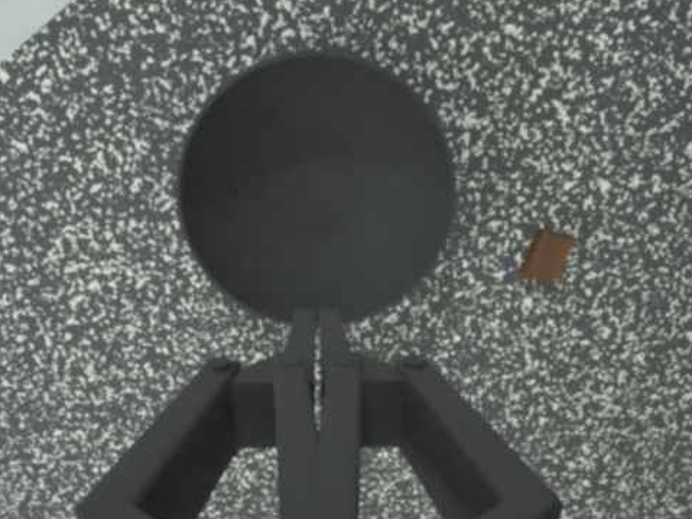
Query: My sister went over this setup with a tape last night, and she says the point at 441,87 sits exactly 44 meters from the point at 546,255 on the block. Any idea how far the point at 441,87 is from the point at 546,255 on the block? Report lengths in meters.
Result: Roughly 0.153 meters. The 44 meters figure must have the wrong number or unit.
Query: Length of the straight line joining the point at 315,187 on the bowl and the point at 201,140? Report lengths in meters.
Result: ~0.094 meters
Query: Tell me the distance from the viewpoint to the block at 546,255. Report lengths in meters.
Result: ~0.418 meters
